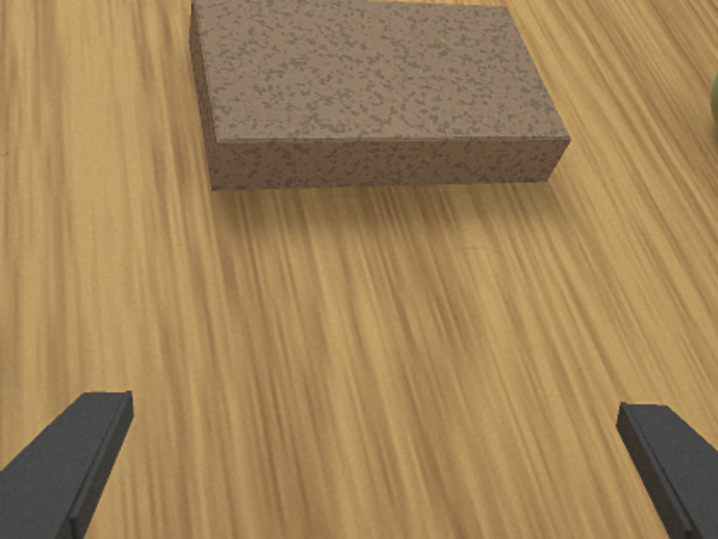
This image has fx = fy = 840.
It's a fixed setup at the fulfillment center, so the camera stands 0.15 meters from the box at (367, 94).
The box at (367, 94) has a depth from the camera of 0.15 meters.
